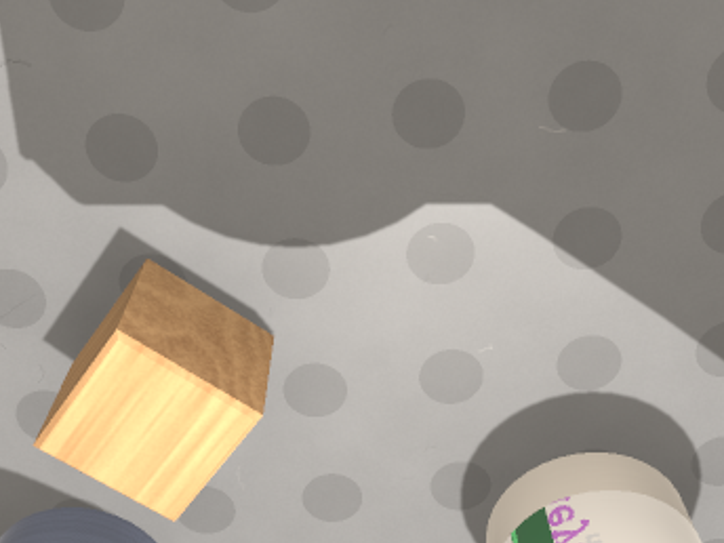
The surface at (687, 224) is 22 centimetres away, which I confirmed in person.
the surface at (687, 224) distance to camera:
22 centimetres.
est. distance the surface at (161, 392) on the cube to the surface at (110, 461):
2.1 centimetres.
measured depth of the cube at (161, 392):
19.8 centimetres.
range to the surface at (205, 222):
21.9 centimetres.
